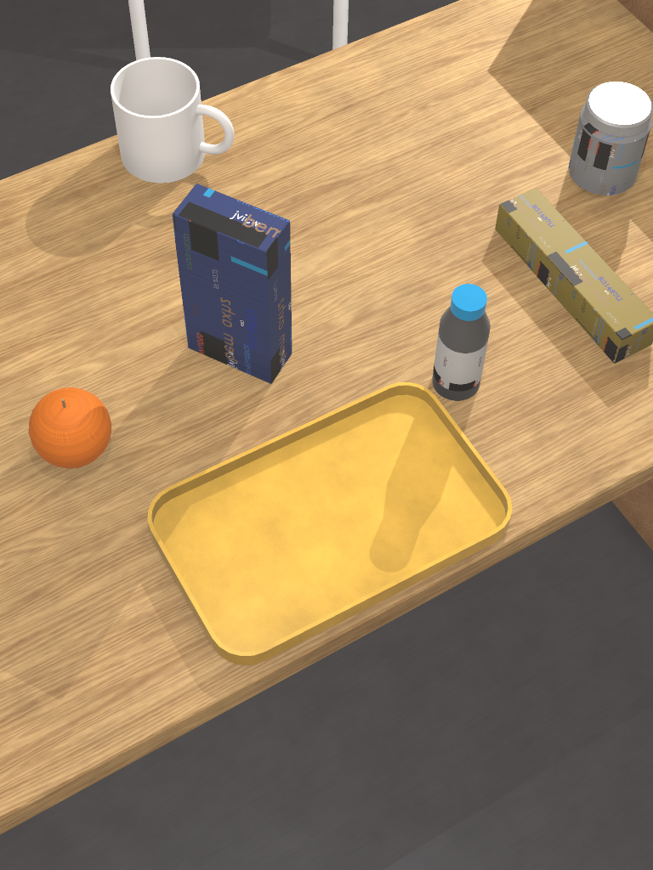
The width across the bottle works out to 43 mm.
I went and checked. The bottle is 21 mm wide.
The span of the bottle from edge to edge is 21 mm.
